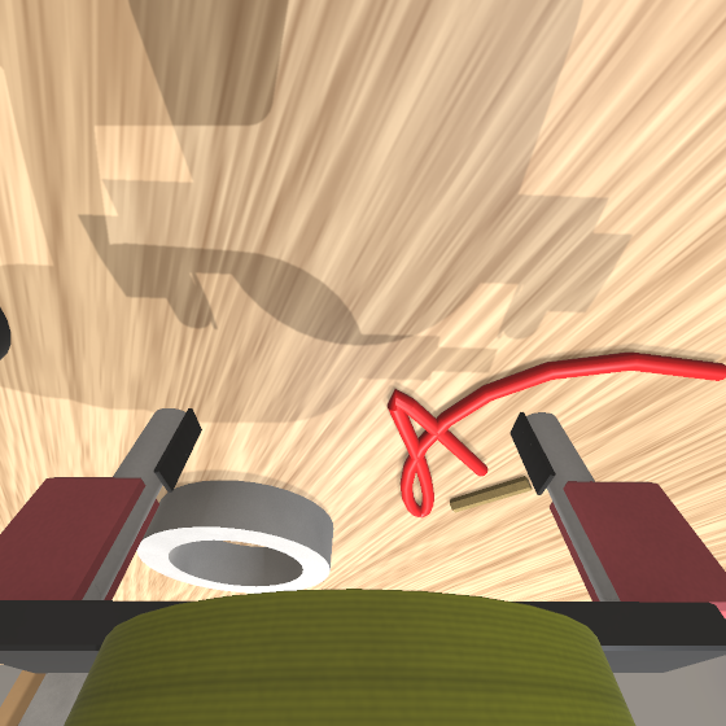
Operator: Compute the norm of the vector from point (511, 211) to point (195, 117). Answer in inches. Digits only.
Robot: 3
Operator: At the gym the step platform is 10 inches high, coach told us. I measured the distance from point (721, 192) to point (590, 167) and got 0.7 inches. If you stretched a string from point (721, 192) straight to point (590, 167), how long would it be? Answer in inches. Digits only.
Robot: 0.7
